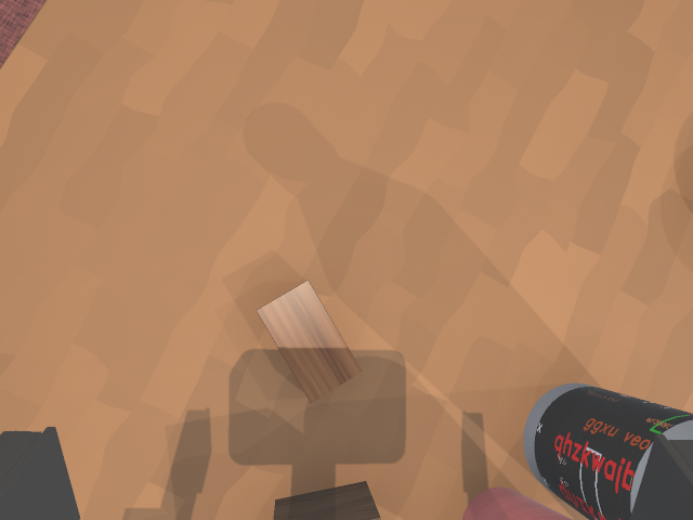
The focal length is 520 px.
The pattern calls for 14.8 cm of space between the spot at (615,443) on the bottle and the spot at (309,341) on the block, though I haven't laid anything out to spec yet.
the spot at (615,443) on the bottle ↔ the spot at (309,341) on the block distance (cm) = 15.9
